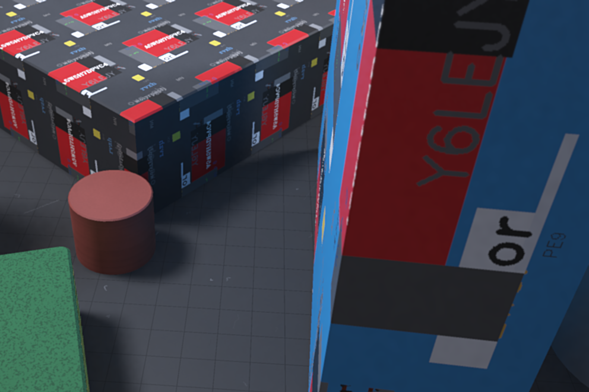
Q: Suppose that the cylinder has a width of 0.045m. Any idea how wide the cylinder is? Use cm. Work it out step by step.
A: Real size ≈ 4.5 cm (from the question)
Answer: 4.5 cm
